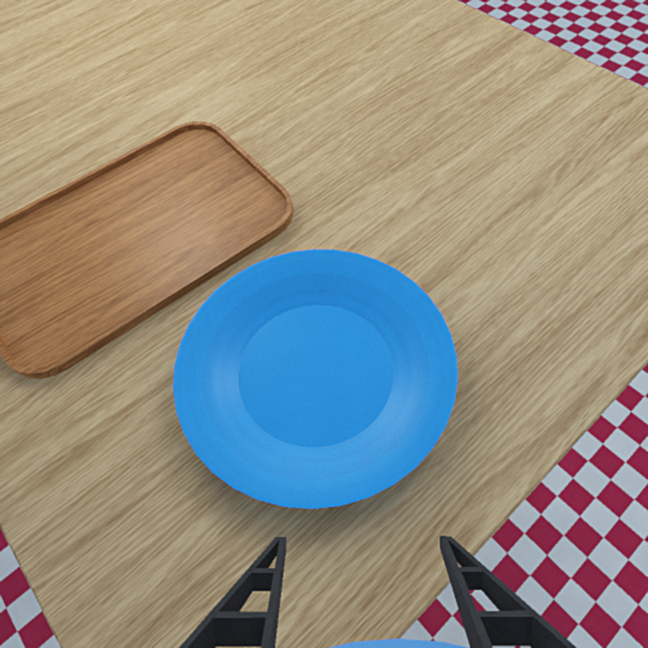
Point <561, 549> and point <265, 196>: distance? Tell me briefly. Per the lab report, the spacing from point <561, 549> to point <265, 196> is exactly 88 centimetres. From what you told me, 88 centimetres.
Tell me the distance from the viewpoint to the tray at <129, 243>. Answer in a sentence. The camera is 47.6 centimetres from the tray at <129, 243>.
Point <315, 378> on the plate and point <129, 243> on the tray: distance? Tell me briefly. 22.8 centimetres
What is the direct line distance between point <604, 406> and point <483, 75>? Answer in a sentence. It comes to 39.7 centimetres.
